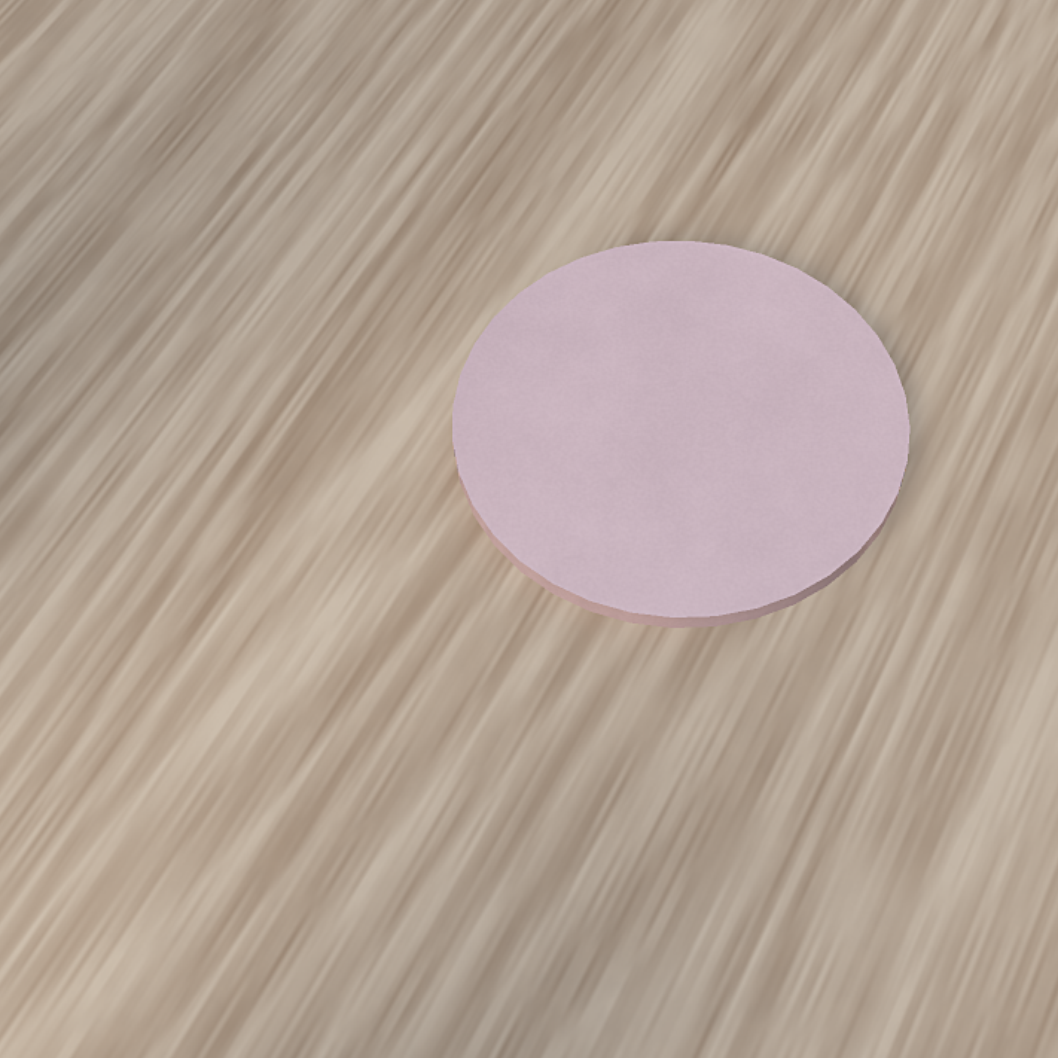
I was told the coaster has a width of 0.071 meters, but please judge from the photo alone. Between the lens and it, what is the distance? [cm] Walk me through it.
True size ≈ 9.0 cm
Edge pixels: (453, 434), (908, 434)
Size in the image = 908 − 453 = 455 px
Focal length ≈ 1960 px
Depth = focal length × true size / size in the image = 1960 × 9.0 / 455 = 38.8 cm
